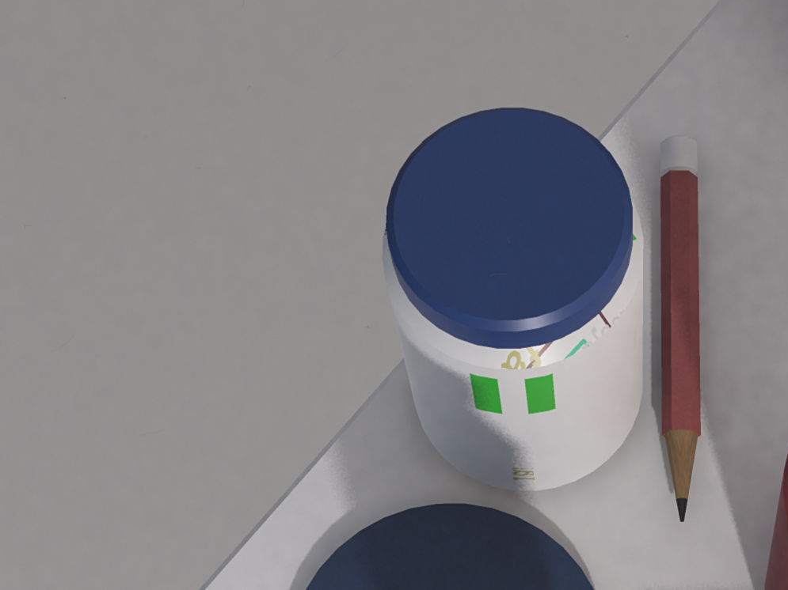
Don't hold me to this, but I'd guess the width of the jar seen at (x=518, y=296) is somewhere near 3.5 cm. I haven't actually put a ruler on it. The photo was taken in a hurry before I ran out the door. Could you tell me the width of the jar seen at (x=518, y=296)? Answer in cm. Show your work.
Distance ≈ 60.3 cm
Edge pixels: (390, 299), (642, 299)
Apparent size = 642 − 390 = 252 px
Focal length ≈ 2460 px
Physical size = distance × apparent size ÷ focal length = 60.3 × 252 ÷ 2460 = 6.2 cm
